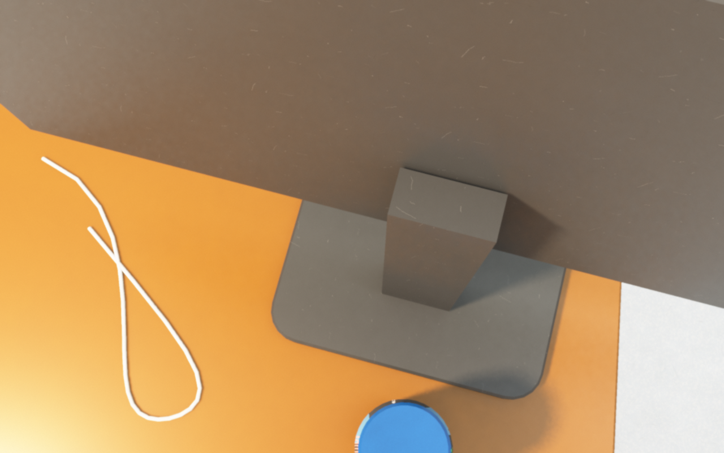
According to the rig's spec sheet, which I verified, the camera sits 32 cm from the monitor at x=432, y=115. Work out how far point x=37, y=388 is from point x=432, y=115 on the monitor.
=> 42 cm
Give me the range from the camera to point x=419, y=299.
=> 60 cm
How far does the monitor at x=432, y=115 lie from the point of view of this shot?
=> 32 cm
